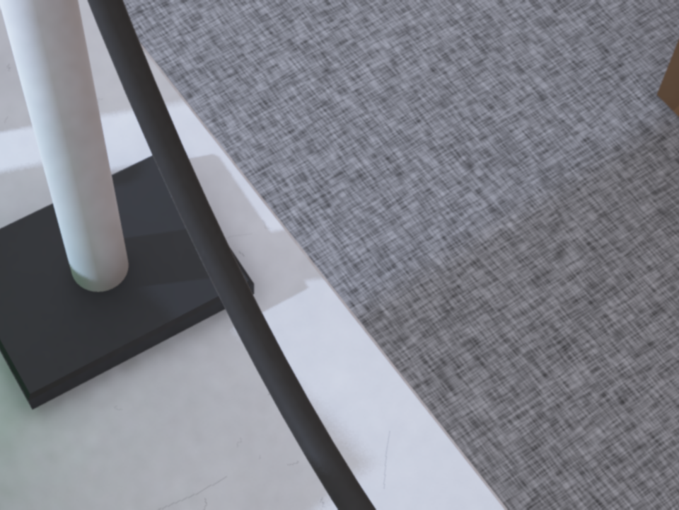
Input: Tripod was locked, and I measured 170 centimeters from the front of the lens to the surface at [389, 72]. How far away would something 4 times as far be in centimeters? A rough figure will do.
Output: 680 centimeters
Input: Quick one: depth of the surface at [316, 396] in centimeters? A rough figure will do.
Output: 67 centimeters
